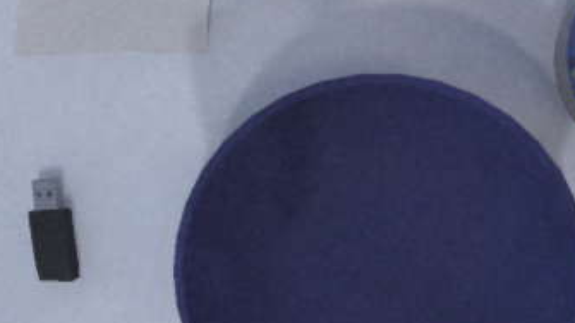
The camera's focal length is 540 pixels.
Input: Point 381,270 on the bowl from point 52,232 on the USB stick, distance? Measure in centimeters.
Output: approx. 12.7 cm
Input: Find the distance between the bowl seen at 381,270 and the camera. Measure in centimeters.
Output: approx. 17.9 cm
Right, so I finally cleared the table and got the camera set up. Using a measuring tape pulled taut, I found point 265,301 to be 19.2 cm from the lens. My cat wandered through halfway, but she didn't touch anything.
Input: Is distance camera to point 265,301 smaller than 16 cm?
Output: no
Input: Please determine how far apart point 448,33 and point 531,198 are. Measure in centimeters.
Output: approx. 6.4 cm
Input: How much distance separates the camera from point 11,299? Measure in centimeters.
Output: approx. 22.5 cm
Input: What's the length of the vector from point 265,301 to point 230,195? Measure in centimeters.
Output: approx. 4.3 cm
